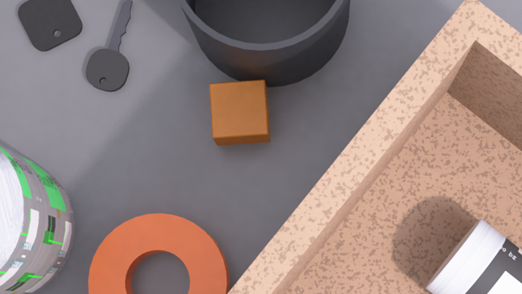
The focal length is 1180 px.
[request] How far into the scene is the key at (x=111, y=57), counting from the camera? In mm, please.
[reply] 608 mm
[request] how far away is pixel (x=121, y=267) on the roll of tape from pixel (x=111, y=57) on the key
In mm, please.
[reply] 110 mm
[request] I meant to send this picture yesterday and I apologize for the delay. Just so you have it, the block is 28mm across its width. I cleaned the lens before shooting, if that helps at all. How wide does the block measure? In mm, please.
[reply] 28 mm
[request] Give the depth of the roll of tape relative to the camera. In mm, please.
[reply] 583 mm
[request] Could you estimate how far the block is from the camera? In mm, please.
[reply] 583 mm
